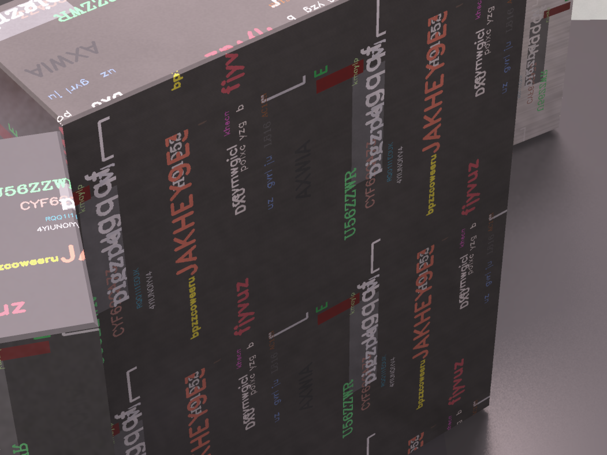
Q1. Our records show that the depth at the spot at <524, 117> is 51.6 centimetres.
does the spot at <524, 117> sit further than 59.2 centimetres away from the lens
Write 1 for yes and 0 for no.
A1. 0

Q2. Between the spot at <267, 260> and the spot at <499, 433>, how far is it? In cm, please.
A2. 11.4 centimetres.

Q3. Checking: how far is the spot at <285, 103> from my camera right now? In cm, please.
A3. 32.5 centimetres.

